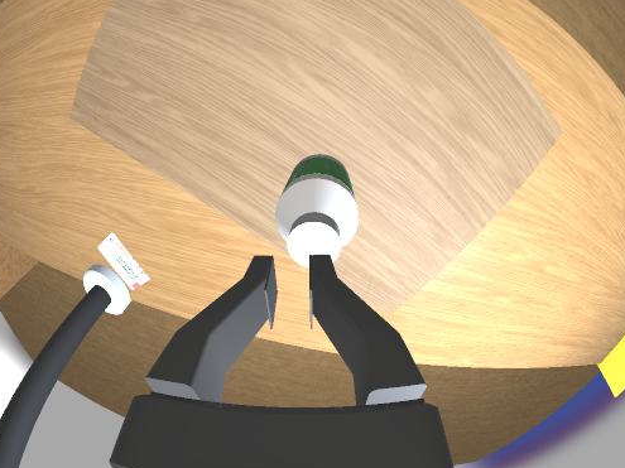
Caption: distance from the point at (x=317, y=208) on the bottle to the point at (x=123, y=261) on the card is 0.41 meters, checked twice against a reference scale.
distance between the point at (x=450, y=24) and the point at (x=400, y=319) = 0.445 meters
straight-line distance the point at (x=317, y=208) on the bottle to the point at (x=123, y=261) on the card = 0.41 meters
